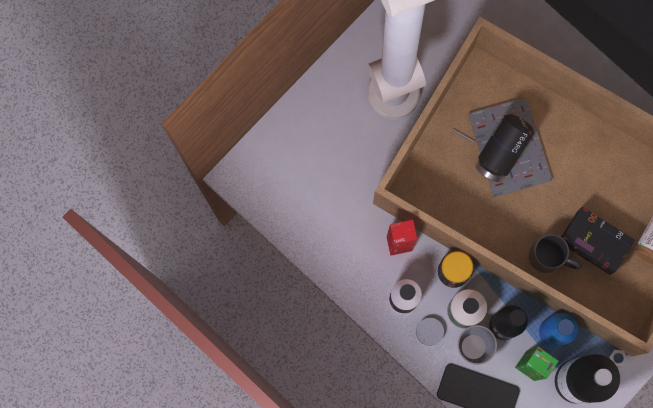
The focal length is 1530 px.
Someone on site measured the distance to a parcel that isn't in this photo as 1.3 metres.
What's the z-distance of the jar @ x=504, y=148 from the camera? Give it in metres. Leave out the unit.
3
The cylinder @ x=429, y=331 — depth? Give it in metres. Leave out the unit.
3
